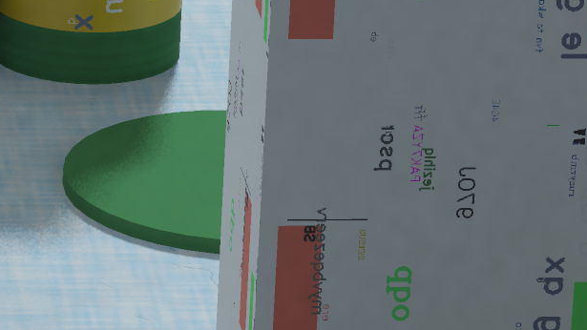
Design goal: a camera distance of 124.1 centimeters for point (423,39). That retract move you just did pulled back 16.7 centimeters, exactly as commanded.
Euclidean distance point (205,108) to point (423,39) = 26.1 centimeters
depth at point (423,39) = 117.9 centimeters
